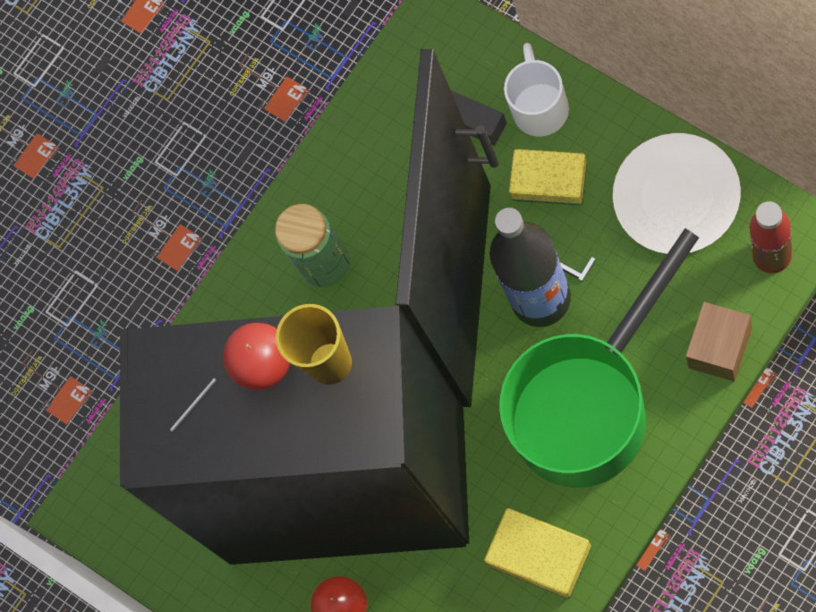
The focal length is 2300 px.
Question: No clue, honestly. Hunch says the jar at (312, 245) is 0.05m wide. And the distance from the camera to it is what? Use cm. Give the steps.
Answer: True span: about 6.4 cm
Edges: (290, 260), (334, 230)
Apparent span = sqrt((334 - 290)^2 + (260 - 230)^2) = 53 px
Depth = focal length * true span / apparent span = 2300 * 6.4 / 53 = 277.7 cm
